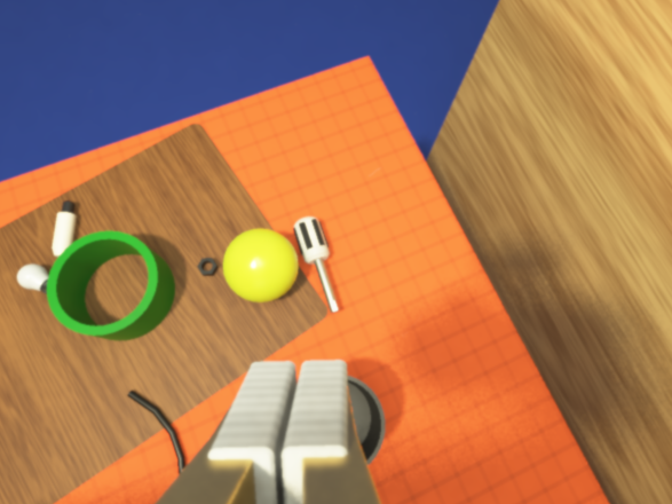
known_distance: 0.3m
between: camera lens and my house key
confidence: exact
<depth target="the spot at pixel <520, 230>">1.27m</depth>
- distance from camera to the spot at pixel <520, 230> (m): 1.27
